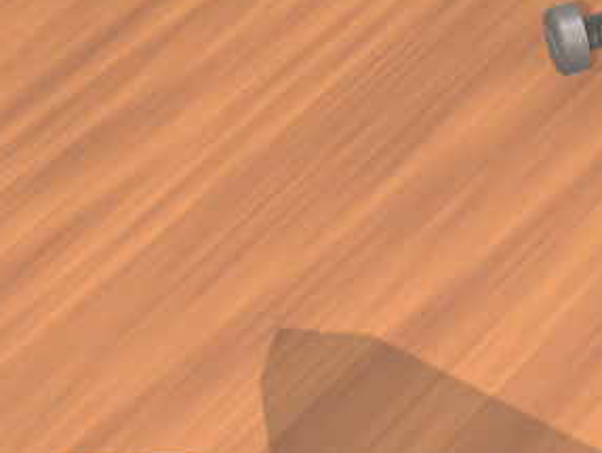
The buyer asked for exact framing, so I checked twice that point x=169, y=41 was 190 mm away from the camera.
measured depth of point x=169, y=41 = 190 mm.
